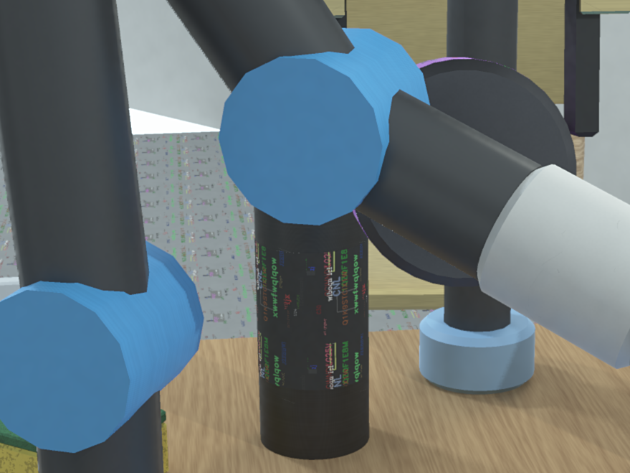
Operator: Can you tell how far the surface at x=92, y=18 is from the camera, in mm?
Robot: 456 millimetres
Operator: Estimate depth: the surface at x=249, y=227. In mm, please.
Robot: 3969 millimetres
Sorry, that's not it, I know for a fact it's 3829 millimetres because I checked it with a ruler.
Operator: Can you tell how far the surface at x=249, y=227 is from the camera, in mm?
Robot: 3829 millimetres
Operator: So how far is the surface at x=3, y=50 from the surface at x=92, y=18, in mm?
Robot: 27 millimetres
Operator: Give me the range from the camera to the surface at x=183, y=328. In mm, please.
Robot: 483 millimetres
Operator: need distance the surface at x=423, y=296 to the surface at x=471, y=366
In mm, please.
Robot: 1132 millimetres
